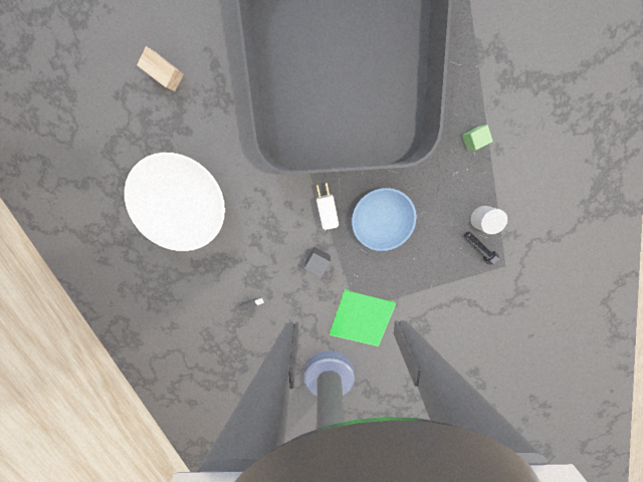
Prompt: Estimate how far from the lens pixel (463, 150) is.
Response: 14.4 inches

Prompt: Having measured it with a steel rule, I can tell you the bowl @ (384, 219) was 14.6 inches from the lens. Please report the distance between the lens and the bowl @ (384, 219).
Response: 14.6 inches

